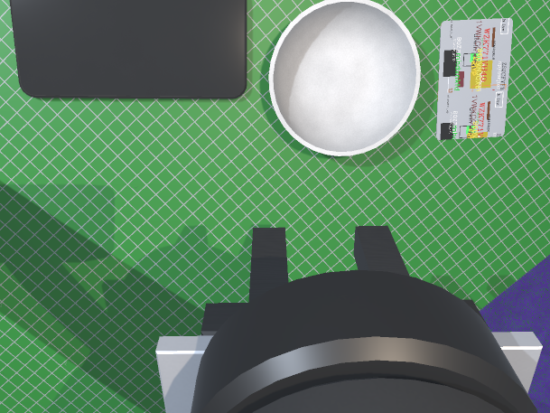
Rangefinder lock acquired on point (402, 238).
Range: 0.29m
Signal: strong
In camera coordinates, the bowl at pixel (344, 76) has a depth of 0.26m.
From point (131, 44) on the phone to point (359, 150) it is 0.13m.
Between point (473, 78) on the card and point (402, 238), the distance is 0.1m.
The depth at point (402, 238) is 0.29m.
